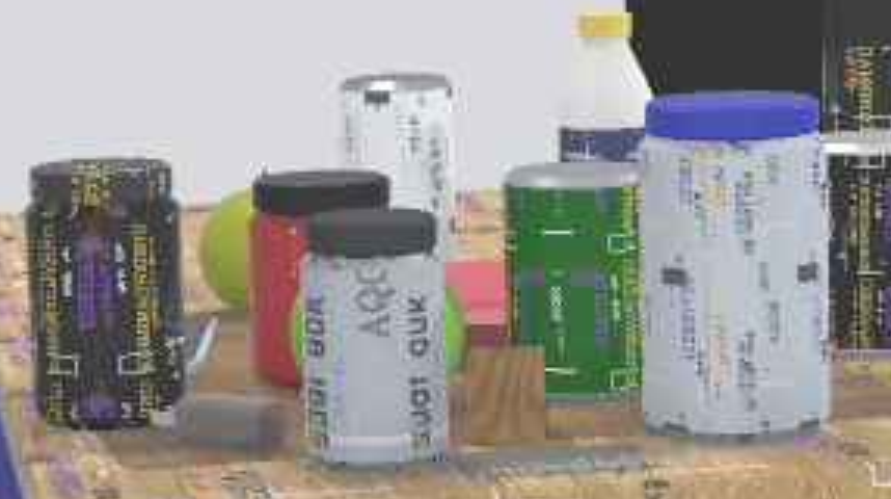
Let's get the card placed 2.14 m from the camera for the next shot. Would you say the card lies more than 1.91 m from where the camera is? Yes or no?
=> no
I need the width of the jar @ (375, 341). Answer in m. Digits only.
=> 0.06
